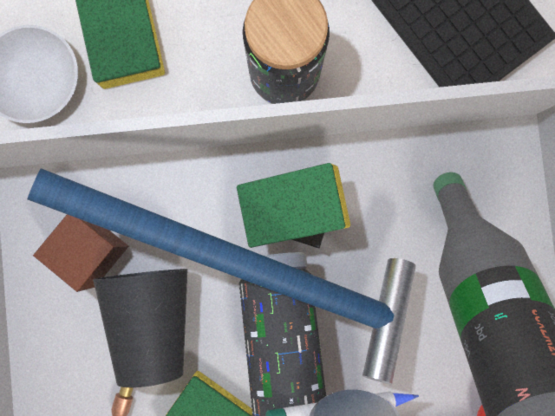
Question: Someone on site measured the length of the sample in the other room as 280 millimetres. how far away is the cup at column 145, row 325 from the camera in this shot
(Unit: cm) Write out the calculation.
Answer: True size ~ 10.4 cm
Edges: (139, 272), (153, 385)
Size in pixels = sqrt((153 - 139)**2 + (385 - 272)**2) = 114 px
Focal length ~ 560 px
Distance from the camera = focal length * true size / size in pixels = 560 * 10.4 / 114 = 51.1 cm
